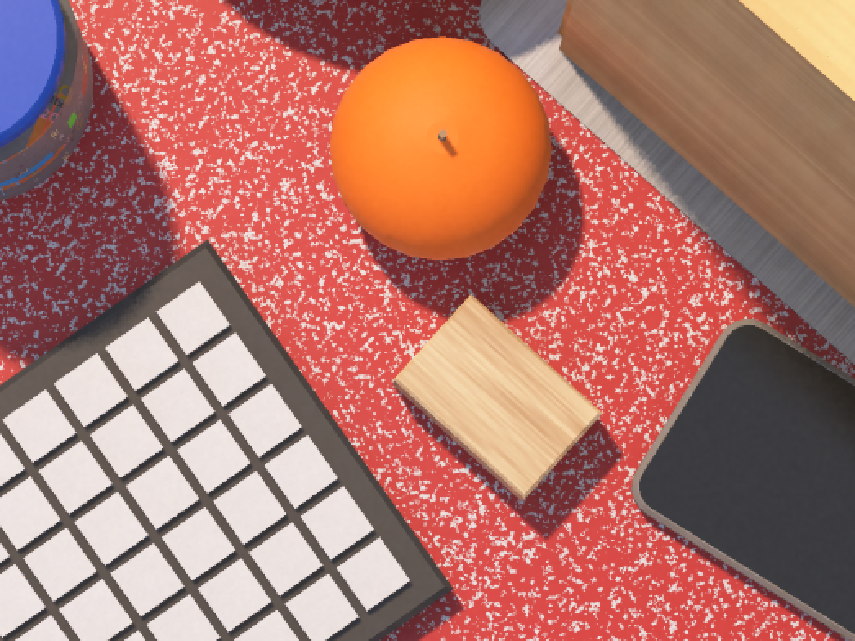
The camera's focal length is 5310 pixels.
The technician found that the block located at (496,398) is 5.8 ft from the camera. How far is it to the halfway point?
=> 2.9 ft
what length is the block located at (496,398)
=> About 0.2 ft
